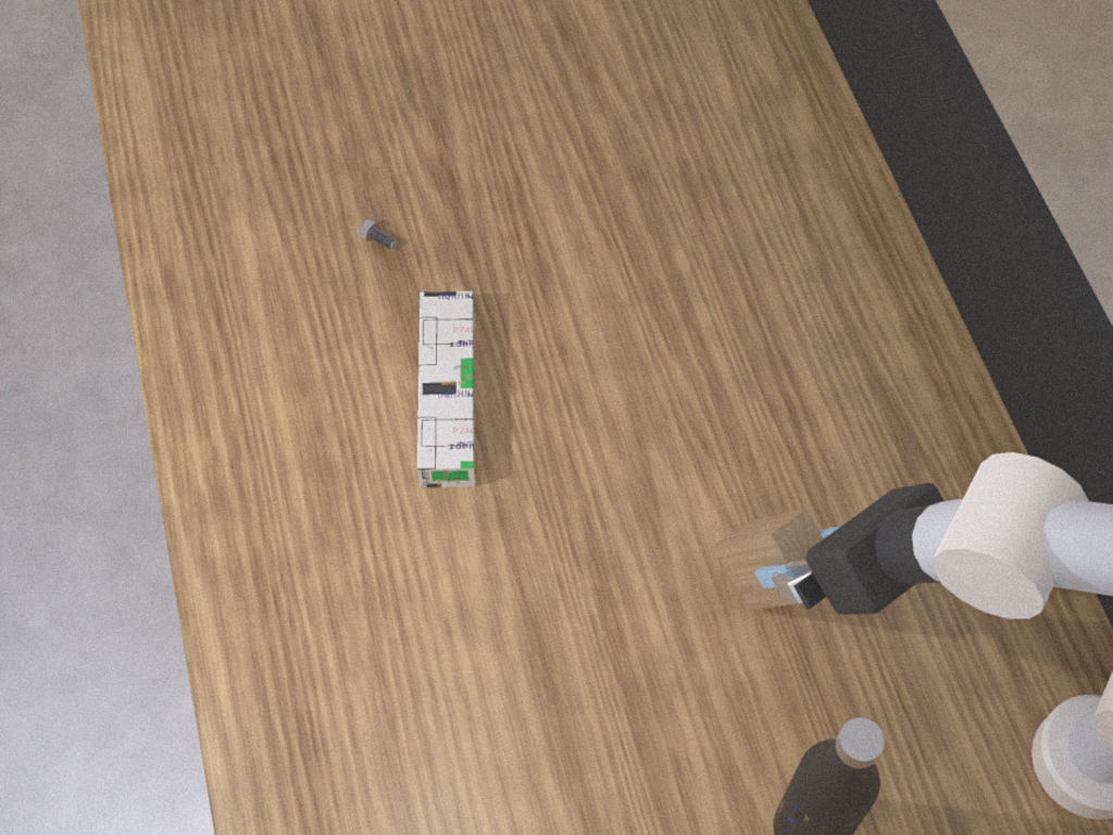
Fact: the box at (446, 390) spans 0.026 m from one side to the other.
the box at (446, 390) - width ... 0.026 m
